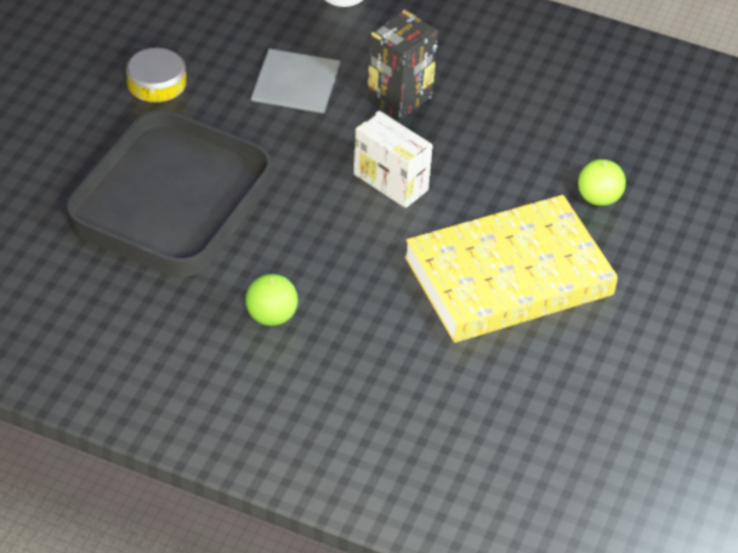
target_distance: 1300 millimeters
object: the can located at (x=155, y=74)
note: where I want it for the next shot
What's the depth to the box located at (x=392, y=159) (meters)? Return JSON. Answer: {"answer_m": 2.69}
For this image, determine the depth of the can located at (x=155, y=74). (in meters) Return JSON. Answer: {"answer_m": 2.84}
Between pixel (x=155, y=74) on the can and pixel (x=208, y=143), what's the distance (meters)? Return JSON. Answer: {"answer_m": 0.14}
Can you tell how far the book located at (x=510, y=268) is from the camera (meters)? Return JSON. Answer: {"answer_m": 2.62}
